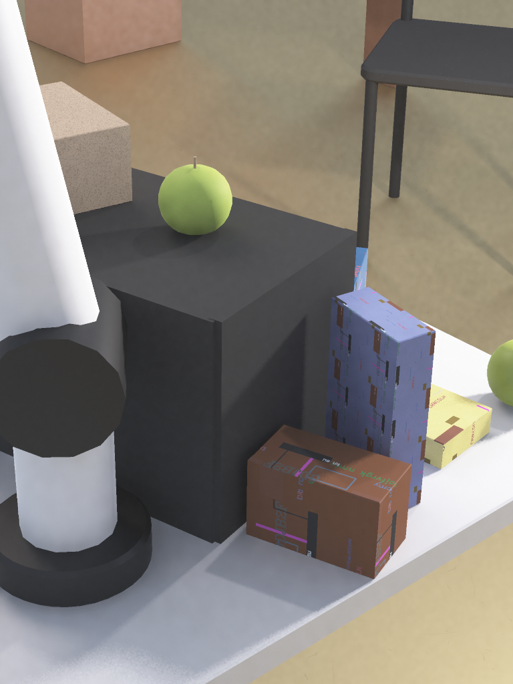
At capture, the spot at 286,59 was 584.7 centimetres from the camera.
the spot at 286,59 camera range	584.7 centimetres.
